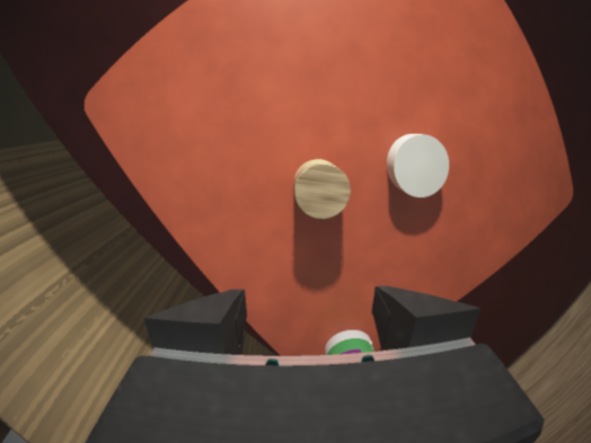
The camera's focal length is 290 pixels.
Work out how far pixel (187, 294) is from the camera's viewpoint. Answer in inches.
Pixel (187, 294) sits 31.1 inches from the camera.

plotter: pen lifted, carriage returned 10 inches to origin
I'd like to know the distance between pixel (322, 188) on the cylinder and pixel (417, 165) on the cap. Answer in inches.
The segment joining pixel (322, 188) on the cylinder and pixel (417, 165) on the cap has a length of 3.7 inches.

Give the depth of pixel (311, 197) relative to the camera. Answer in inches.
Seen from the camera, pixel (311, 197) lies at a depth of 9.1 inches.

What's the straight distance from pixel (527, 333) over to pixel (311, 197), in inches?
In the real scene, pixel (527, 333) and pixel (311, 197) are separated by 17.8 inches, point to point.

